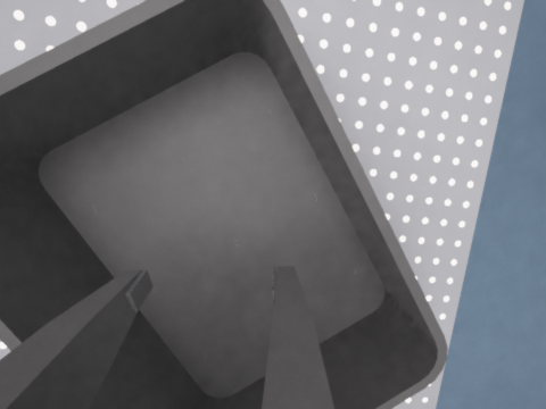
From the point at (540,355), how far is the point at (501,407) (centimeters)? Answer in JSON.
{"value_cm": 30.8}
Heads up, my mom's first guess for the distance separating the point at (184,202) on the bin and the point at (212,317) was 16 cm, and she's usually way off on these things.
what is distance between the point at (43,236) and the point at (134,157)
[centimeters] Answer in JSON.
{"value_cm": 7.8}
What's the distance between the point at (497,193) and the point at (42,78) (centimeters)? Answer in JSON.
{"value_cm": 130.6}
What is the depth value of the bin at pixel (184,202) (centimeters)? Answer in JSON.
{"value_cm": 23.3}
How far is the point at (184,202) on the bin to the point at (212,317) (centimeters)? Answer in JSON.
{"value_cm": 10.4}
